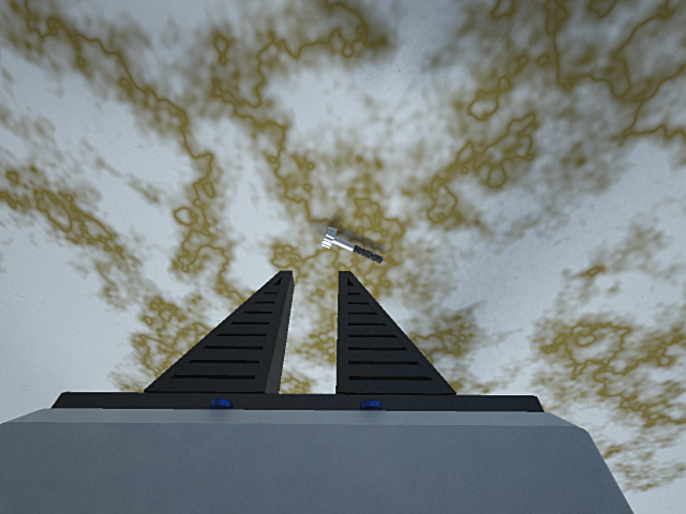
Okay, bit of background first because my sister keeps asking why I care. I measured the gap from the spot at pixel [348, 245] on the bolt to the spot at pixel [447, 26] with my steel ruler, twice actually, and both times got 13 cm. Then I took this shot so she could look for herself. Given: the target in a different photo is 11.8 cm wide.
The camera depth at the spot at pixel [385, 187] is 19.3 cm.
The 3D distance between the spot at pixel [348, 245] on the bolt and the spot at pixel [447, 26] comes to 13 cm.
